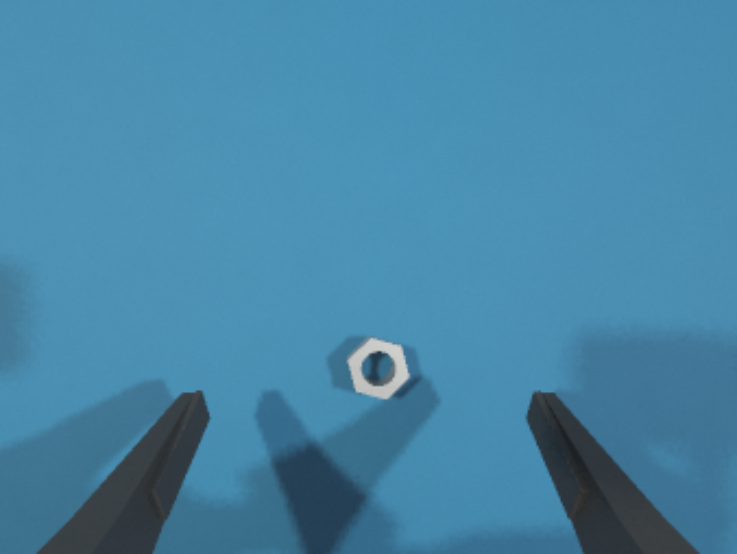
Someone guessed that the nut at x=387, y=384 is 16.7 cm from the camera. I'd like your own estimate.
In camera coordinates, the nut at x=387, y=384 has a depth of 14.2 cm.
